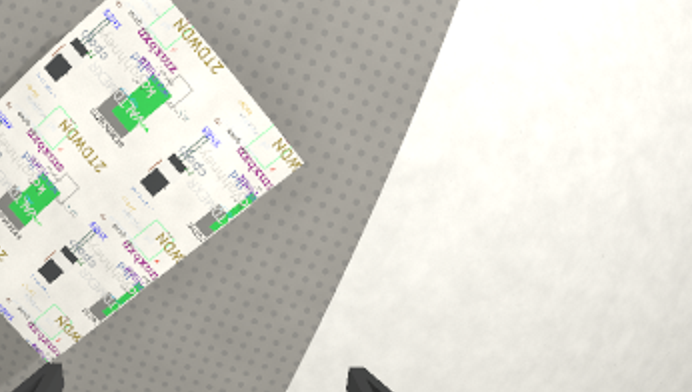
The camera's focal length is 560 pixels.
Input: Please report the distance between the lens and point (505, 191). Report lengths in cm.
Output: 123.8cm from the camera.
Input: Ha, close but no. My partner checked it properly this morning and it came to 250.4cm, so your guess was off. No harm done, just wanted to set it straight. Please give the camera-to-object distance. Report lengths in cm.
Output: The stated value is 250.4cm.
